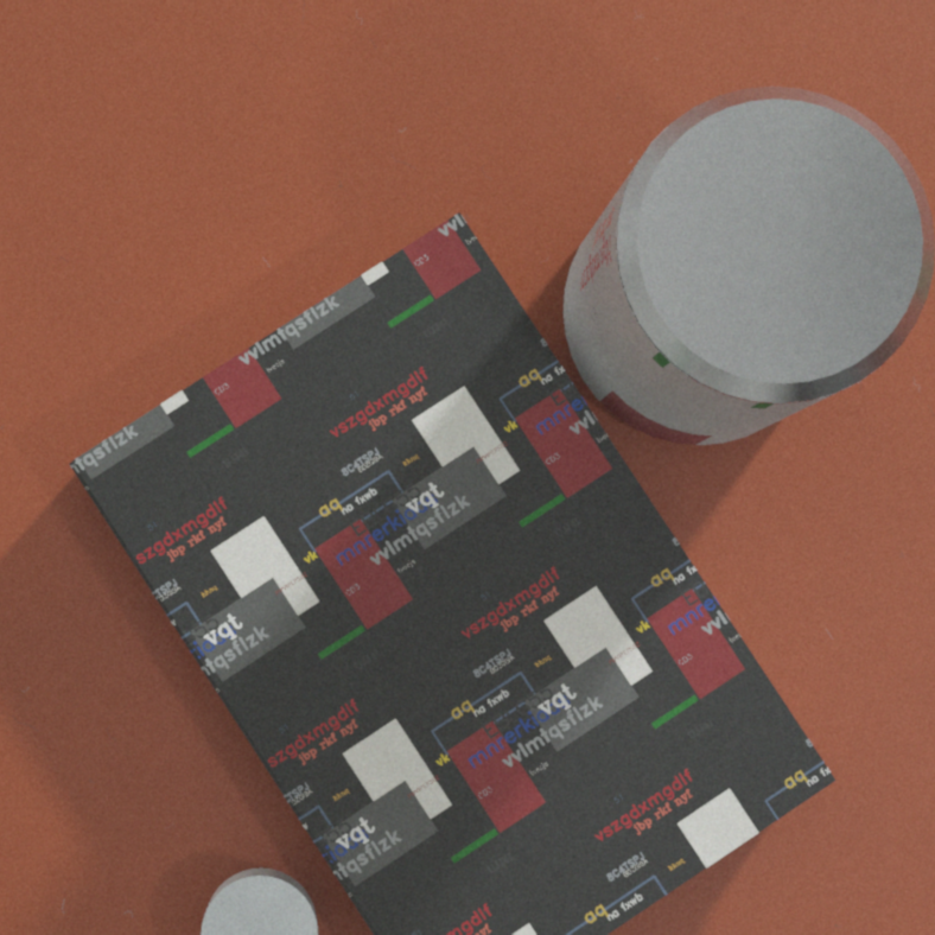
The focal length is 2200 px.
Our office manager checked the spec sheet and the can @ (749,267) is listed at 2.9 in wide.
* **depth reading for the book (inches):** 23.3
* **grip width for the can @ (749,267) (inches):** 2.9
